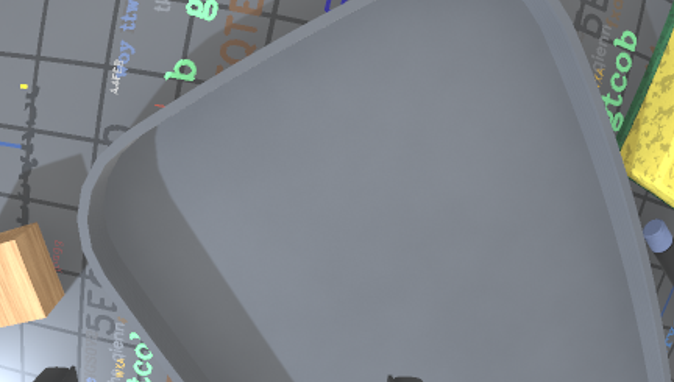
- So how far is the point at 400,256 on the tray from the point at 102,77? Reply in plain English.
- The Euclidean distance from the point at 400,256 on the tray to the point at 102,77 measures 12.2cm.
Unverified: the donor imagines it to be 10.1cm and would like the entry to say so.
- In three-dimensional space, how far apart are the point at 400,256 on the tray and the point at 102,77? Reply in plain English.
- The point at 400,256 on the tray and the point at 102,77 are 12.2cm apart.
